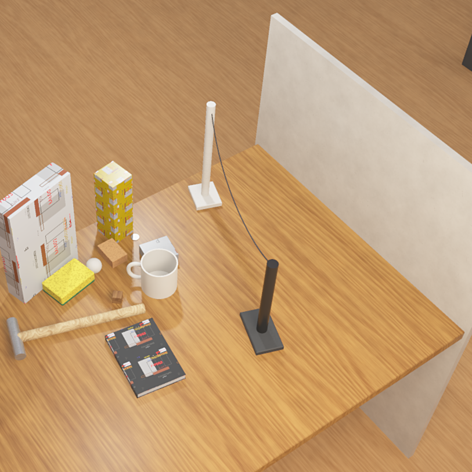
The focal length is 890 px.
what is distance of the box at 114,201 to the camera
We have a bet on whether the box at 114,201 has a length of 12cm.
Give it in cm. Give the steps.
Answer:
Actual size ≈ 21.1 cm
Edge pixels: (112, 161), (114, 240)
Size in the image = √((114 − 112)² + (240 − 161)²) = 79 px
Depth = focal length × actual size ÷ size in the image = 890 × 21.1 ÷ 79 = 237.7 cm
